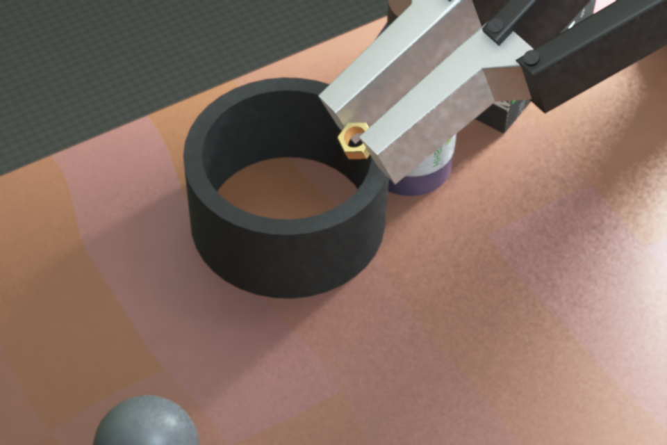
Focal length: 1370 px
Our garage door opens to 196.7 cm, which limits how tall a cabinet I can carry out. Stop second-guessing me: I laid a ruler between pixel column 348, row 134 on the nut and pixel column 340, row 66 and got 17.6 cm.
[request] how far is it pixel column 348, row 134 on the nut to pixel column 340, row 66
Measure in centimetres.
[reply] 17.6 cm
